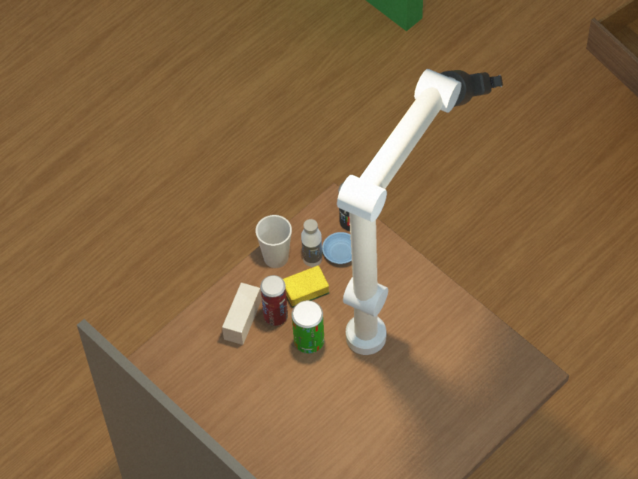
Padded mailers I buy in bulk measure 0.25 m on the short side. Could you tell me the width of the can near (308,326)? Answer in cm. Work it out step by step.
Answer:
Distance from the camera: about 372.9 cm
Endpoints: (293, 328), (323, 325)
Size in pixels = sqrt((323 - 293)^2 + (328 - 325)^2) = 30 px
Focal length: about 1780 px
Actual size = distance from the camera * size in pixels / focal length = 372.9 * 30 / 1780 = 6.3 cm
